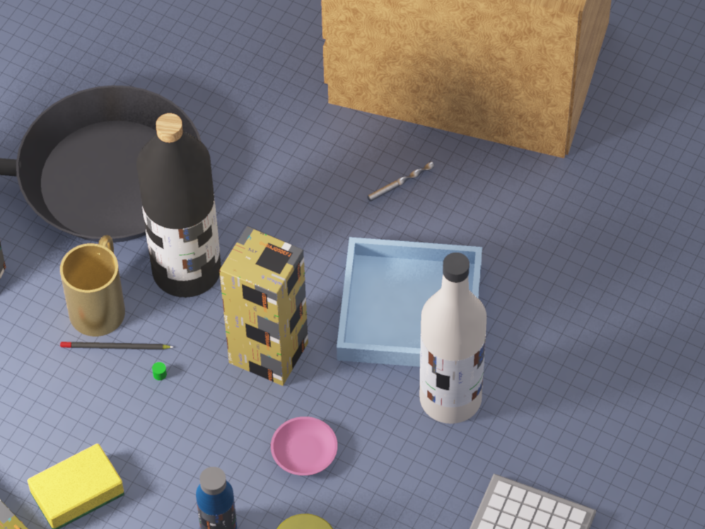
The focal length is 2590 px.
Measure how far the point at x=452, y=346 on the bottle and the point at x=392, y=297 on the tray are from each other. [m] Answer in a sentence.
A string stretched from the point at x=452, y=346 on the bottle to the point at x=392, y=297 on the tray would measure 0.26 metres.
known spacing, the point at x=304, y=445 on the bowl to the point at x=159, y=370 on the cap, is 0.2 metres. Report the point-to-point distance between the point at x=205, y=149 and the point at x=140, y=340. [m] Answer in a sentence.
A string stretched from the point at x=205, y=149 to the point at x=140, y=340 would measure 0.28 metres.
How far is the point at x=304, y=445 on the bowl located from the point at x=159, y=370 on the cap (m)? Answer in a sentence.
The straight-line distance between the point at x=304, y=445 on the bowl and the point at x=159, y=370 on the cap is 0.2 metres.
